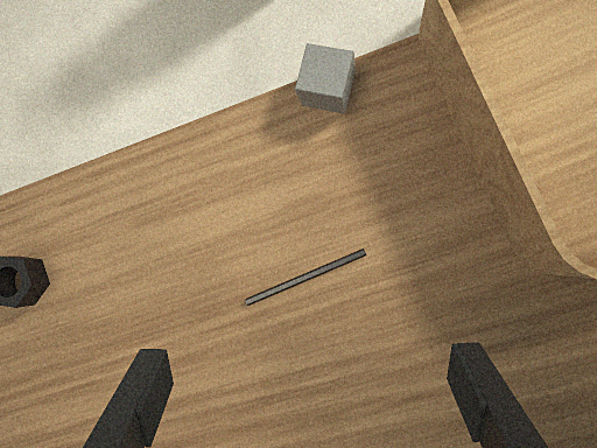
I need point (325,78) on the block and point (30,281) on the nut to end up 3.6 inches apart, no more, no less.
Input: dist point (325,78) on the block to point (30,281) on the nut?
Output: 7.3 inches
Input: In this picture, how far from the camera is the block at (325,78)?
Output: 7.7 inches
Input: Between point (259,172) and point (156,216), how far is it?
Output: 2.4 inches
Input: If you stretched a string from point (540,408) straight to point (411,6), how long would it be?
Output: 8 inches
